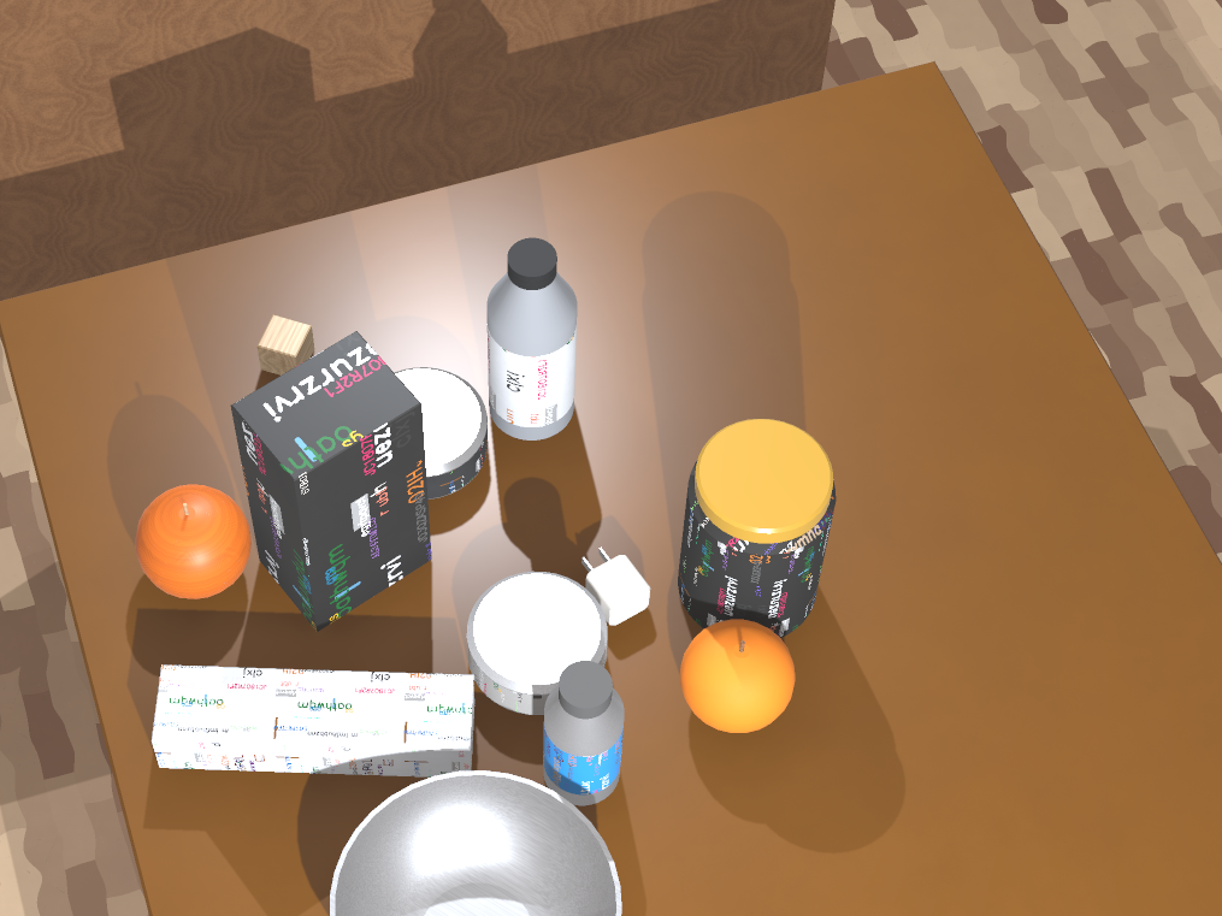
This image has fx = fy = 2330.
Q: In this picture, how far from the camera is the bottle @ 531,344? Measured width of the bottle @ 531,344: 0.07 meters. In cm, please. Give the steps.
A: Physical size = 7.0 cm (your figure)
Opposite edges: (488, 339), (576, 339)
Size in pixels = 576 - 488 = 88 px
Distance from the camera = focal length * physical size / size in pixels = 2330 * 7.0 / 88 = 185.3 cm
